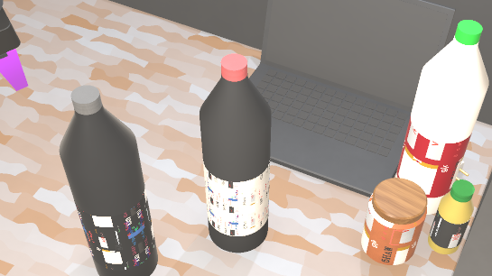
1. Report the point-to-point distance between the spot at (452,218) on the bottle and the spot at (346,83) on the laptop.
36.8 cm.
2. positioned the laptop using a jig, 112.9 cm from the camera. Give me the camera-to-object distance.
112.9 cm.
